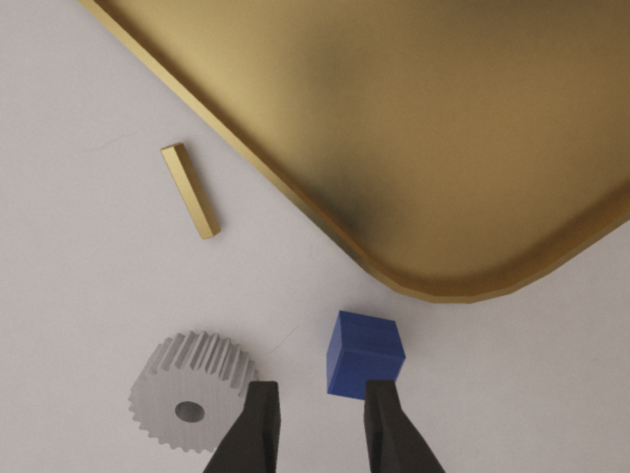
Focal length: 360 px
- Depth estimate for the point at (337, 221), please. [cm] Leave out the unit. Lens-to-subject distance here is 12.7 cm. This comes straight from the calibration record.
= 12.7
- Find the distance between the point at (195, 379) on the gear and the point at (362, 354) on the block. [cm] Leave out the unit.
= 6.3
